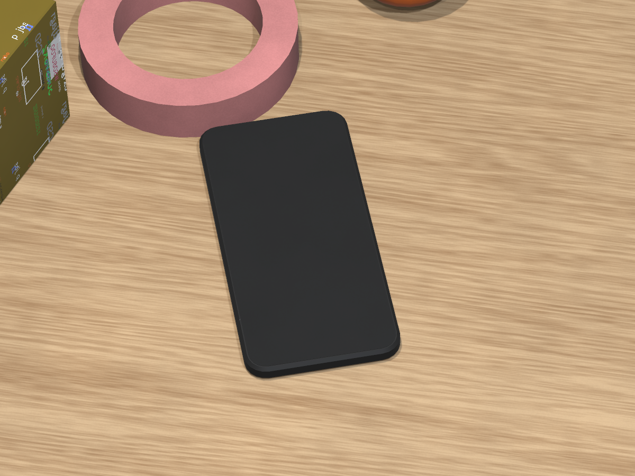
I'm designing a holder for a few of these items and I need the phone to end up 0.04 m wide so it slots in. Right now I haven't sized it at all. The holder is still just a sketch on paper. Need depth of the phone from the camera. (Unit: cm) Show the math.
Physical span: about 7.5 cm
Edges: (222, 259), (373, 227)
Span in pixels = sqrt((373 - 222)^2 + (259 - 227)^2) = 154 px
Focal length: about 2980 px
Distance from the camera = focal length * physical span / span in pixels = 2980 * 7.5 / 154 = 145.1 cm
